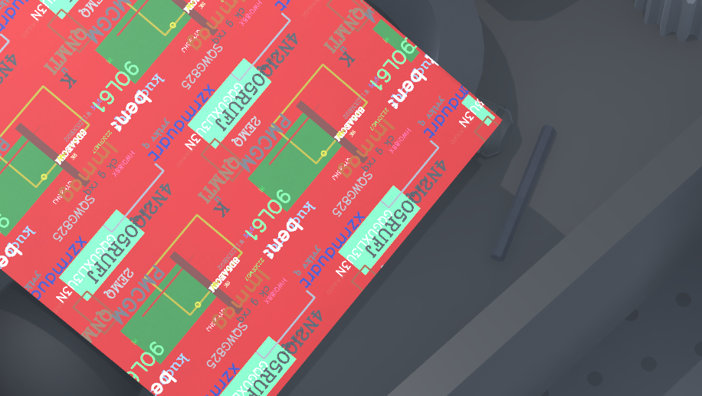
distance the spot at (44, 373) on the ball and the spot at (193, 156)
75 mm
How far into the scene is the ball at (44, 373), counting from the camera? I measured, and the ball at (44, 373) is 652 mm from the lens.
652 mm
